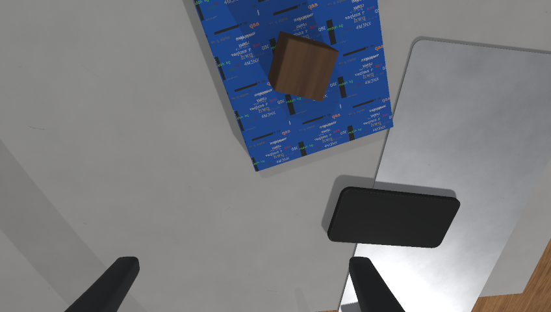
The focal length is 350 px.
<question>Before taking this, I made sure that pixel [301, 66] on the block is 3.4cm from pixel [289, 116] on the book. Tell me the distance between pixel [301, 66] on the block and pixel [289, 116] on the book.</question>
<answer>3.4cm.</answer>
